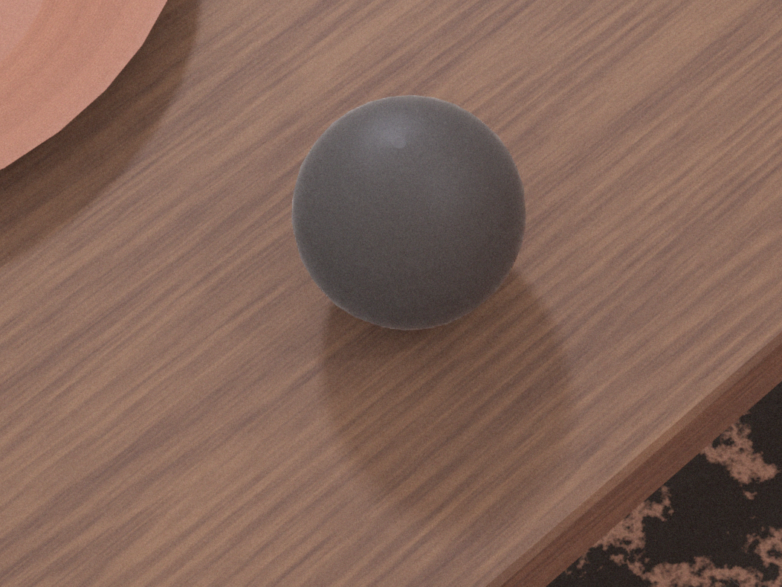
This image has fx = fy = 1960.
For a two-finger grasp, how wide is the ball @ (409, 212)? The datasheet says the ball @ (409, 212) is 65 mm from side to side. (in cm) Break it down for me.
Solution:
Physical size = 6.5 cm, as given
So the width is 6.5 cm.
